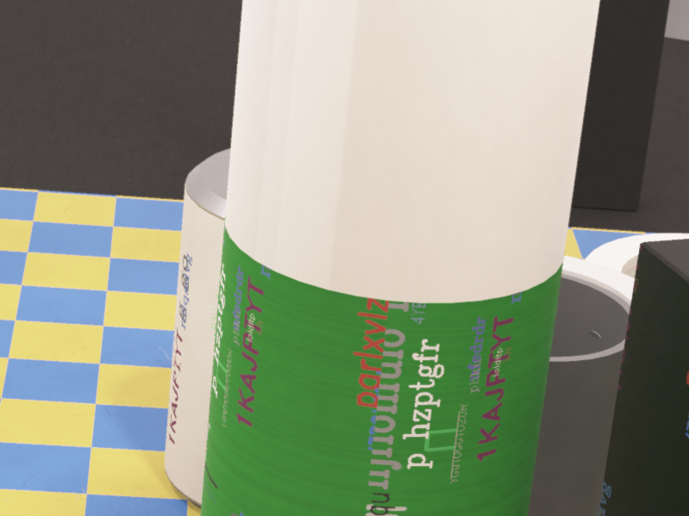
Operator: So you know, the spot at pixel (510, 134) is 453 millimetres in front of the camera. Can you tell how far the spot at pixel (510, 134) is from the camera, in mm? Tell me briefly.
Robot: The camera is 453 millimetres from the spot at pixel (510, 134).
